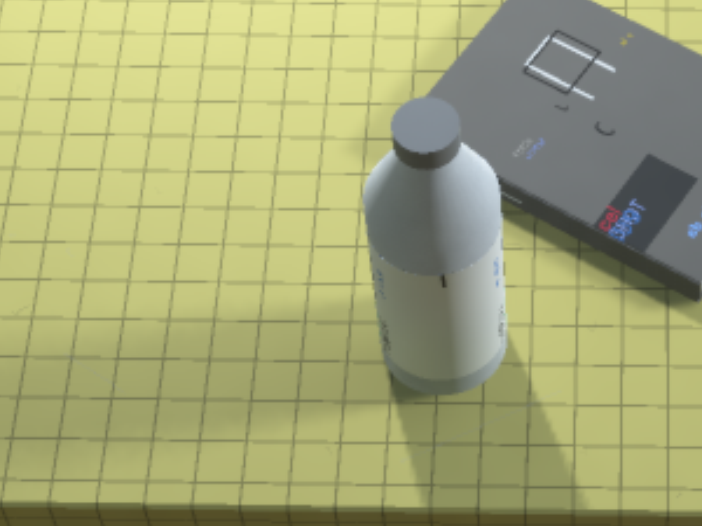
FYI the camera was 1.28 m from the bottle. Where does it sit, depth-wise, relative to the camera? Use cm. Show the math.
Depth ≈ 128.0 cm, as given
So the depth is 128.0 cm.
